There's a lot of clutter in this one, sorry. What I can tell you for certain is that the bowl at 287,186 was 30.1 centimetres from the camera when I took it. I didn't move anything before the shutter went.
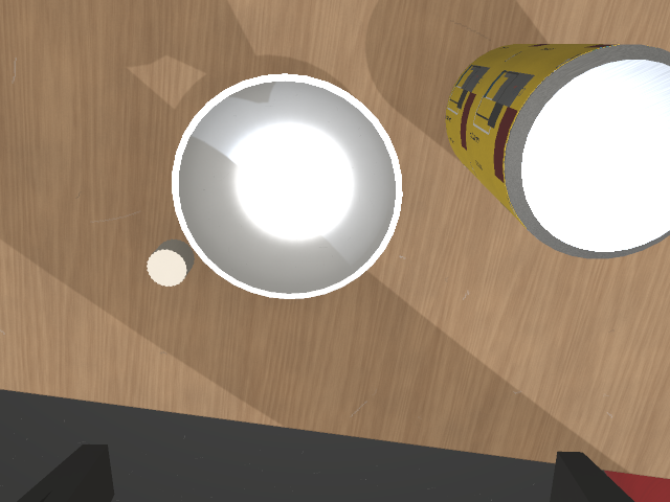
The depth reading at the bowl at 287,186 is 30.1 centimetres.
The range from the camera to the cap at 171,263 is 30.2 centimetres.
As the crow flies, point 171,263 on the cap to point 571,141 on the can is 20.4 centimetres.
